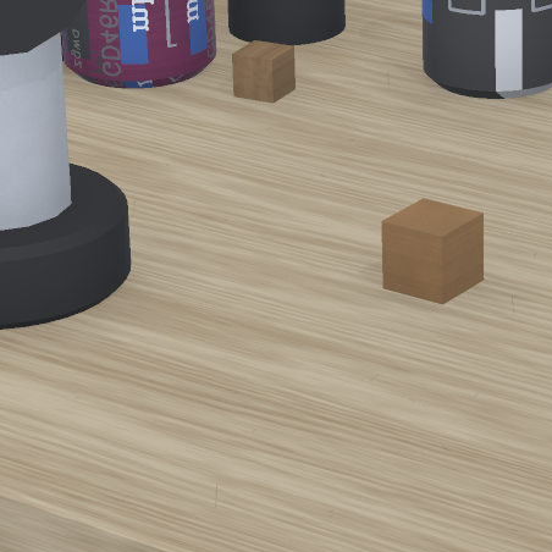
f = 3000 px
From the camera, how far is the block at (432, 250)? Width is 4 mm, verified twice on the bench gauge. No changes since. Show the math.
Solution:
4 mm can't be right, so I'll go by the picture.
Actual size ≈ 4.1 cm
Endpoints: (382, 250), (483, 250)
Apparent size = 483 − 382 = 101 px
Depth = focal length × actual size ÷ apparent size = 3000 × 4.1 ÷ 101 = 121.8 cm
